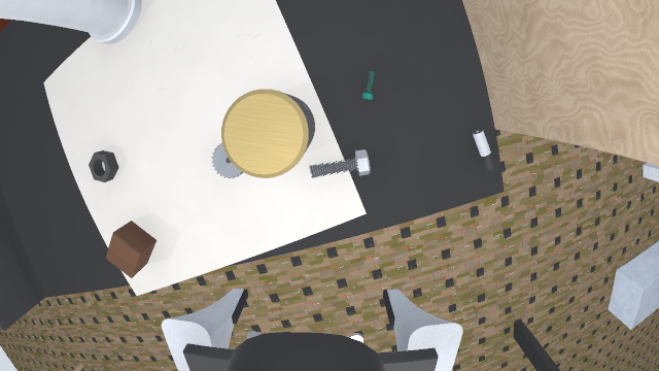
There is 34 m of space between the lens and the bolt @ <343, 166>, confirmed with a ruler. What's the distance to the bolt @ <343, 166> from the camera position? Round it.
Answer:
I think there's been a mix-up: it looks like 34 cm, not 34 m.
